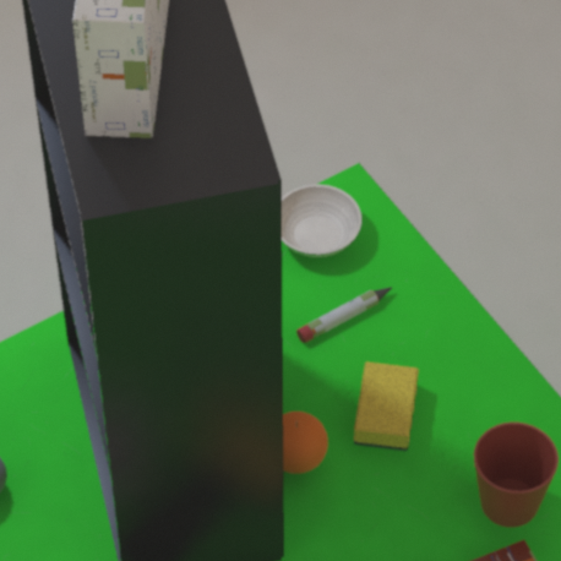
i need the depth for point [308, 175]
3.7 m

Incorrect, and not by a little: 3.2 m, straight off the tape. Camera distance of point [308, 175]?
3.2 m

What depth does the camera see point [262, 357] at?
1.94 m

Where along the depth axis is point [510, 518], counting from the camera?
2.21 m

